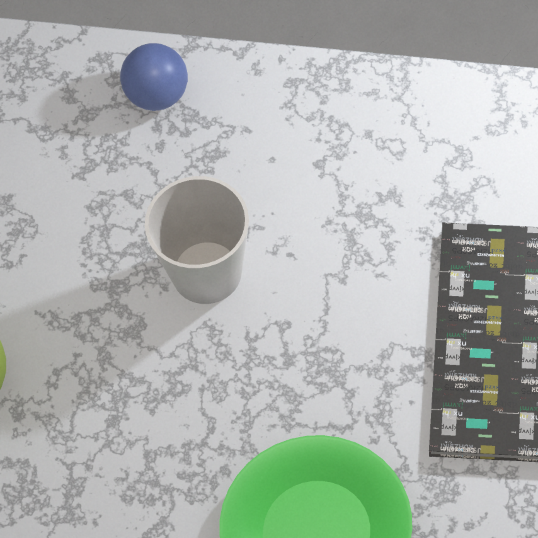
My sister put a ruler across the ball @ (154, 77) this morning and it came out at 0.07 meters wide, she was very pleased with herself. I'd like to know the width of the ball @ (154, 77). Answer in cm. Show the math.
True size: about 7.0 cm (as stated)
Answer: 7.0 cm
